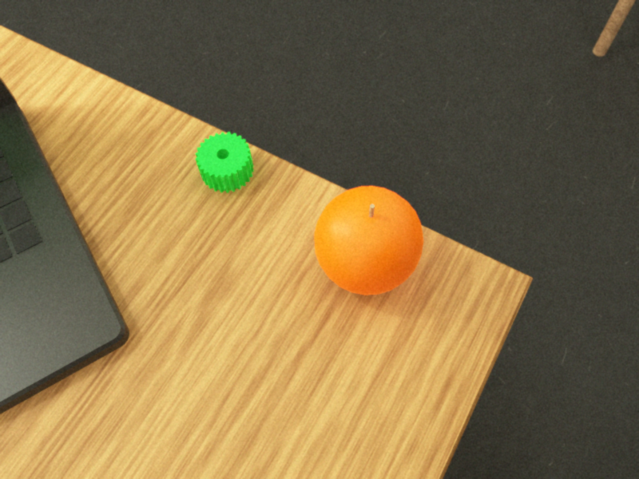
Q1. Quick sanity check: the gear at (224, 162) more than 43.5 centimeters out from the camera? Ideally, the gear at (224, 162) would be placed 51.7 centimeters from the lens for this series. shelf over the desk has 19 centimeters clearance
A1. No.

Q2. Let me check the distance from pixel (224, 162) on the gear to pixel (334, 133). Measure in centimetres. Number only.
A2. 86.2

